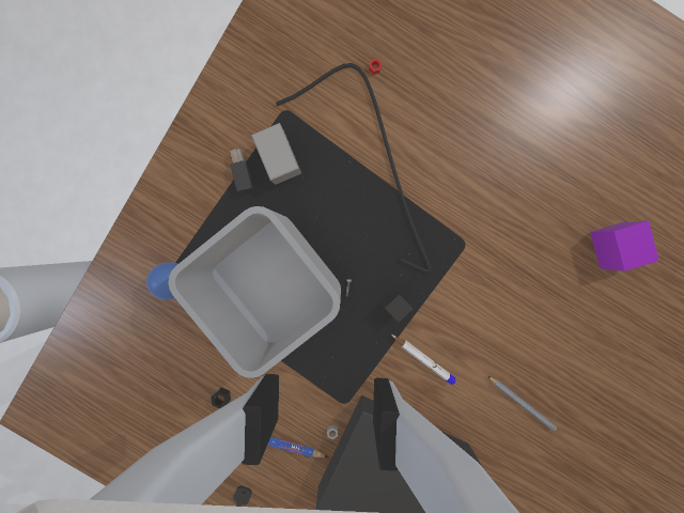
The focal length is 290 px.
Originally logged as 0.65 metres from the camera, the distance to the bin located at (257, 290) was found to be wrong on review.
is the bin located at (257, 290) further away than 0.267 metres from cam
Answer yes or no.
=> yes
